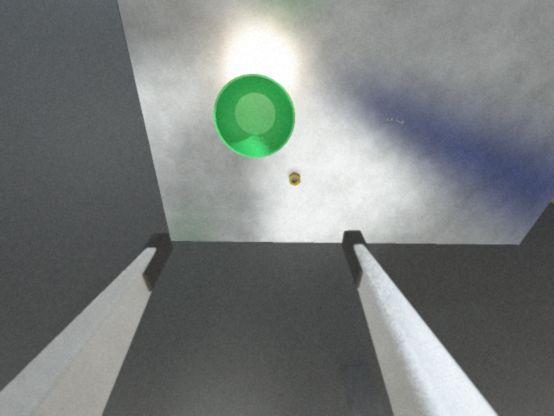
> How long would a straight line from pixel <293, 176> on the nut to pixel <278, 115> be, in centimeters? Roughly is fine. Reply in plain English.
Measured in 3D, the distance from pixel <293, 176> on the nut to pixel <278, 115> is 10 centimetres.
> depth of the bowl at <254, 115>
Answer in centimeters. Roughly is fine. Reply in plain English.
The z-distance from the camera to the bowl at <254, 115> is 38 centimetres.
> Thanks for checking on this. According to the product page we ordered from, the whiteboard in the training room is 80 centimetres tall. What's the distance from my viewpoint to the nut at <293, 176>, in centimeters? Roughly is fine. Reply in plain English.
The distance from the camera to the nut at <293, 176> is 43 centimetres.
